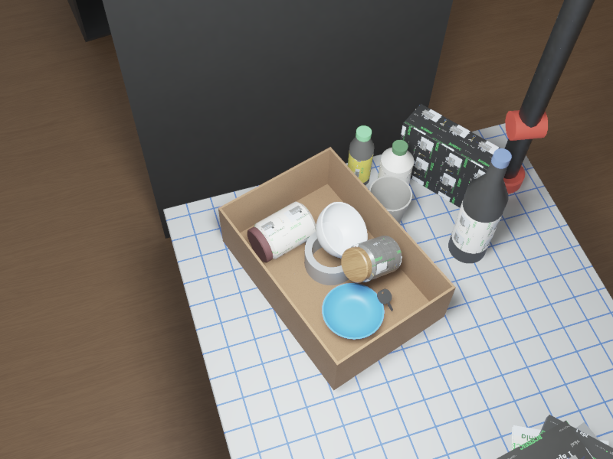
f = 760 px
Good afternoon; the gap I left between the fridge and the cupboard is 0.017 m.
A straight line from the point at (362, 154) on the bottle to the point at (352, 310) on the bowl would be 0.3 m long.
